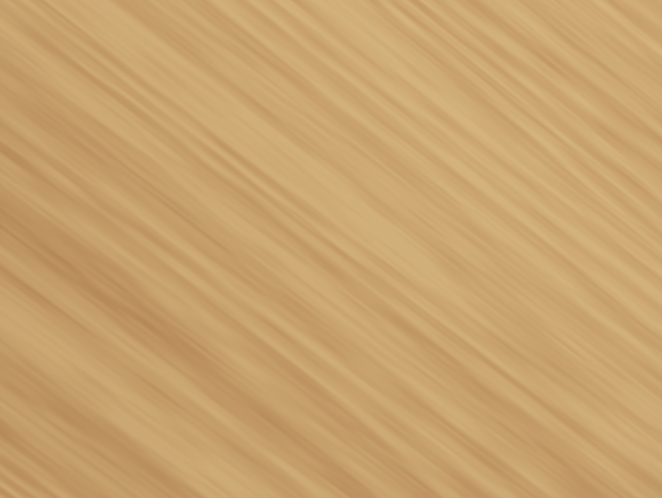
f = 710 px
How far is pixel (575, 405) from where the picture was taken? 16.8 centimetres.
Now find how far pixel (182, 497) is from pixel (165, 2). 12 centimetres.
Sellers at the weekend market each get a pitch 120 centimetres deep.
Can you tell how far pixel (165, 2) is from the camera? 19.5 centimetres.
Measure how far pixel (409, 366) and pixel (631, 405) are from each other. 5.8 centimetres.
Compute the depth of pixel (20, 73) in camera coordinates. 19.2 centimetres.
